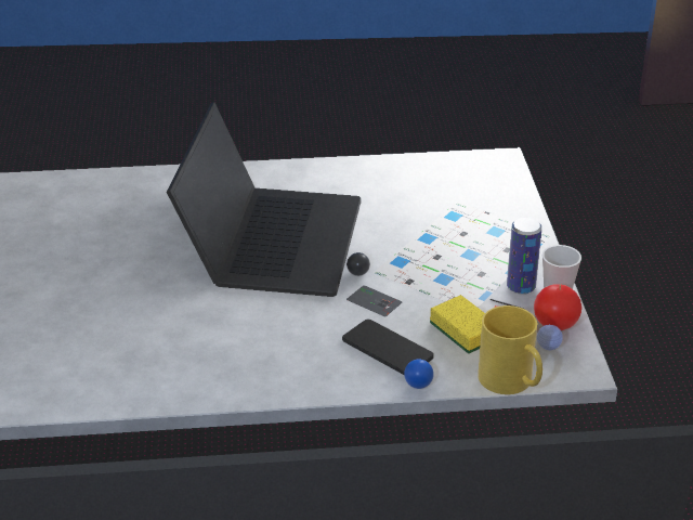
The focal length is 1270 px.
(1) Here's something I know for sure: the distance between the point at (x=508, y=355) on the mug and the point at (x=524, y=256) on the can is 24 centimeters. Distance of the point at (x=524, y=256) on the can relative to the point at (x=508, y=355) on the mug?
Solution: 24 centimeters
